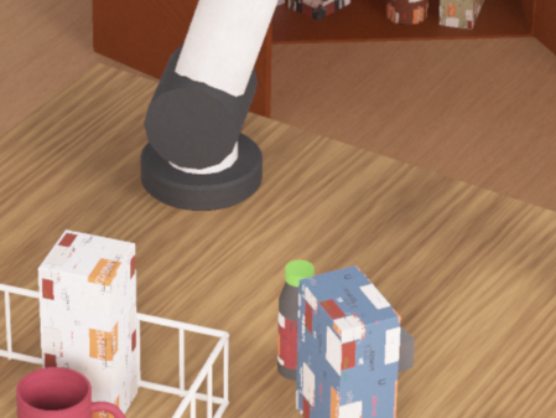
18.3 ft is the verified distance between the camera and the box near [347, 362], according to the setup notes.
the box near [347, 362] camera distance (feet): 18.3
